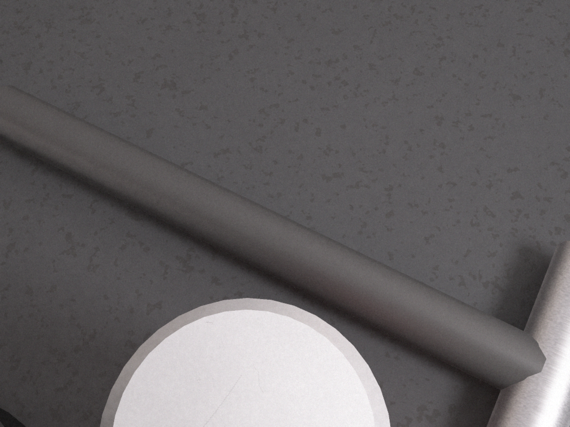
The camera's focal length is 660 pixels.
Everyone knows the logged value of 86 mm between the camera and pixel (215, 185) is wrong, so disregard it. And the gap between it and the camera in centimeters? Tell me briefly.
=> Somewhere near 28.2 cm.
